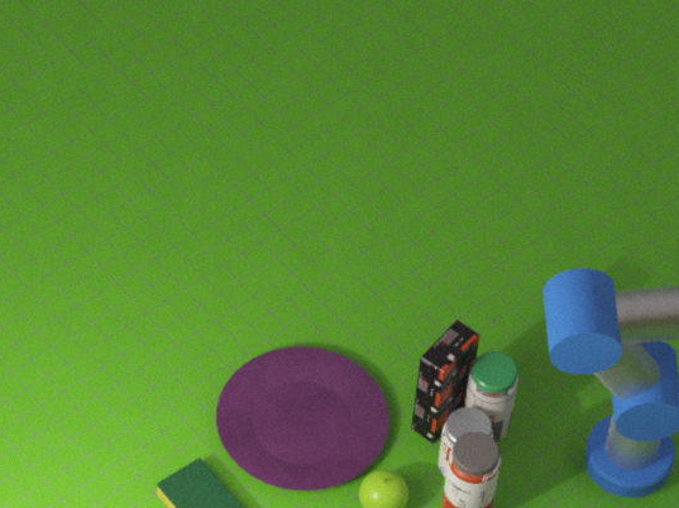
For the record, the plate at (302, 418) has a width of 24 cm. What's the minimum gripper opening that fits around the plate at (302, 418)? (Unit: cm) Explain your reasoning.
True span = 24.0 cm (your figure)
So the width is 24.0 cm.
